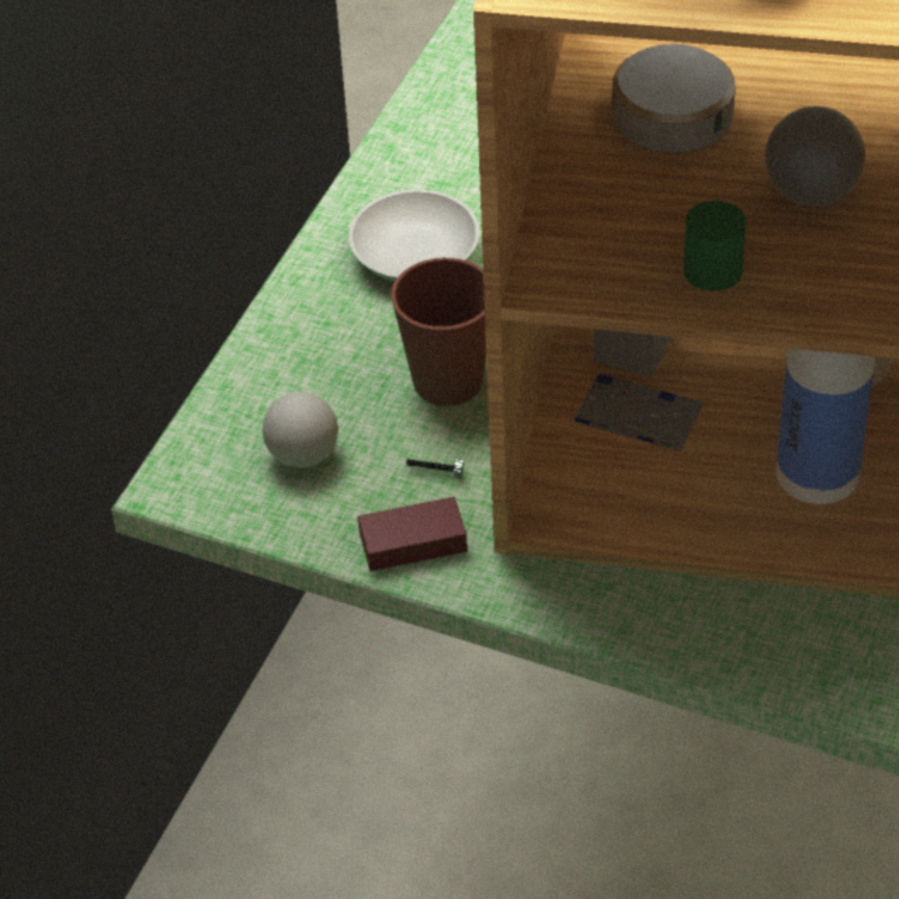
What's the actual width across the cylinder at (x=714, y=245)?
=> 0.04 meters.
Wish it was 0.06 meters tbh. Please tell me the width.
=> 0.04 meters.
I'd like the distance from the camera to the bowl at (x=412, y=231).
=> 1.98 meters.
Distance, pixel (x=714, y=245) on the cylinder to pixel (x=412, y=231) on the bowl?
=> 0.49 meters.
